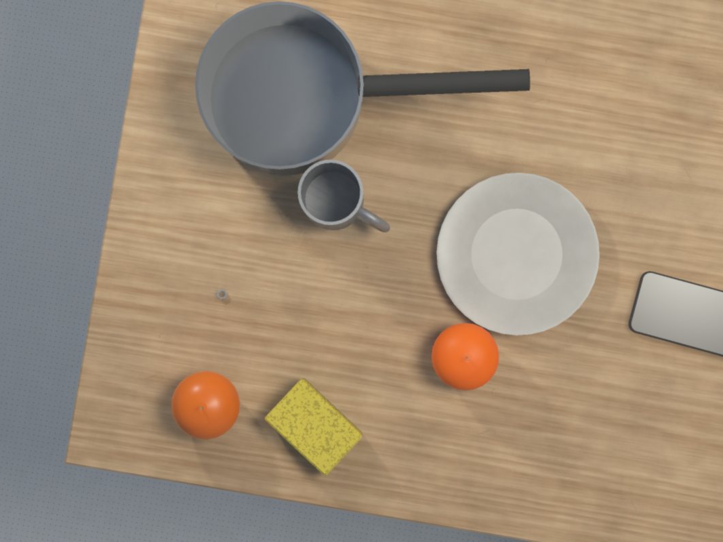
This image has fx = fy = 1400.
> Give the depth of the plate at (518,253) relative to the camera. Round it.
1.5 m.
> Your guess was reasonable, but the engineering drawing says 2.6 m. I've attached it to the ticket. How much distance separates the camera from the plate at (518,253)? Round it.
2.6 m.
